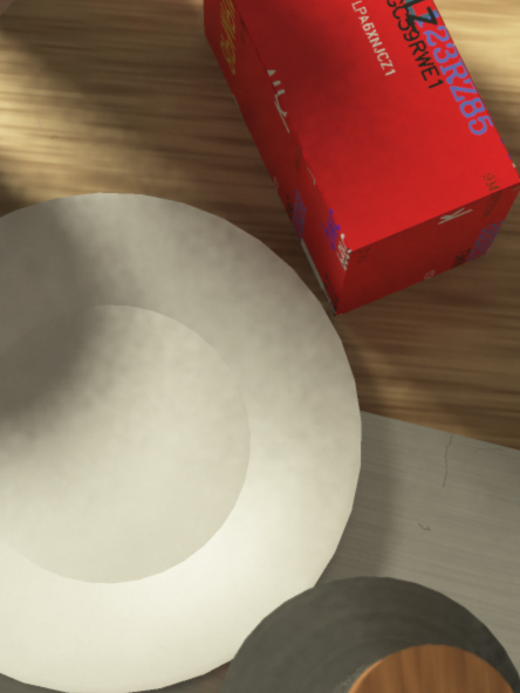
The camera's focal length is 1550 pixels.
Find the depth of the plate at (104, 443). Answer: The plate at (104, 443) sits 56.6 centimeters from the camera.
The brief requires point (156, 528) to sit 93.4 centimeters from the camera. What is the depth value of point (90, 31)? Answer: Relative to the camera, point (90, 31) sits at a depth of 61.1 centimeters.
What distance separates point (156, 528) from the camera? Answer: The z-distance from the camera to point (156, 528) is 55.9 centimeters.
